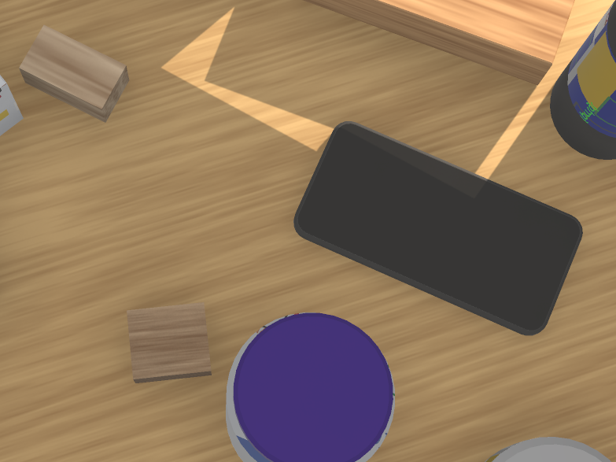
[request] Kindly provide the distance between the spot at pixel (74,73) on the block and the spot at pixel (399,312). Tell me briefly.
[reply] Close to 21.6 cm.
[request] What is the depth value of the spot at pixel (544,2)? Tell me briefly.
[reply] 73.9 cm or so.
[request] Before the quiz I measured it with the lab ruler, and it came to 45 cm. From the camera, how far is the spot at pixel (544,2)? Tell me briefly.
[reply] 45 cm from the camera.
